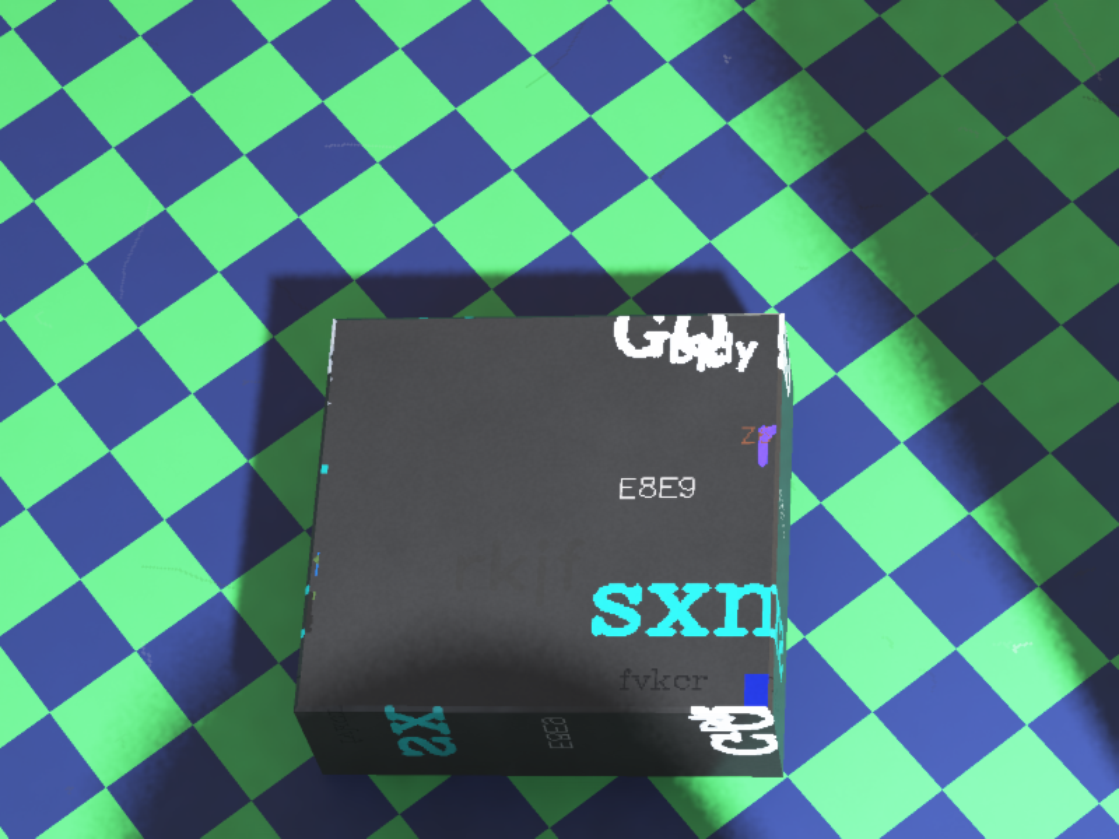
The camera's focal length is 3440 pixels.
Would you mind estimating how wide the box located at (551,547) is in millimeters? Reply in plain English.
Edge to edge, the box located at (551,547) spans 83mm.

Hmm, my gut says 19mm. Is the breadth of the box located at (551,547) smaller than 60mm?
no

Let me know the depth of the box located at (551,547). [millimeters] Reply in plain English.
The camera is separated from the box located at (551,547) by 596mm.

